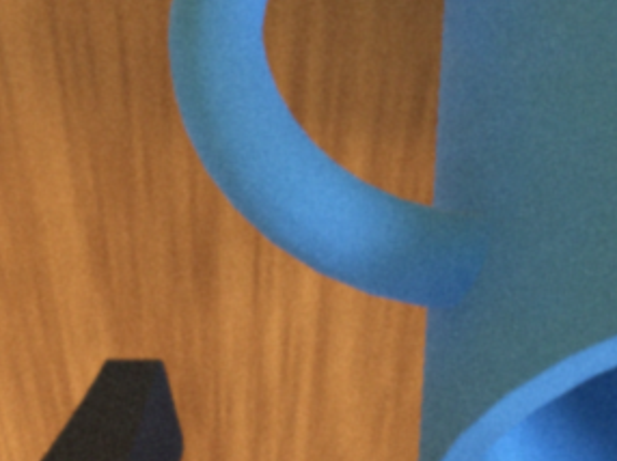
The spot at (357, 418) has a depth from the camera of 26.8 cm.
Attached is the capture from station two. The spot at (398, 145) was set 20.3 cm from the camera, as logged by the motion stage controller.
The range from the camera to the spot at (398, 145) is 20.3 cm.
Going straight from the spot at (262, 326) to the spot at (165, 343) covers 2.7 cm.
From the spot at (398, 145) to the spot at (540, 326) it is 12.7 cm.
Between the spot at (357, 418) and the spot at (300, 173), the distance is 18.7 cm.
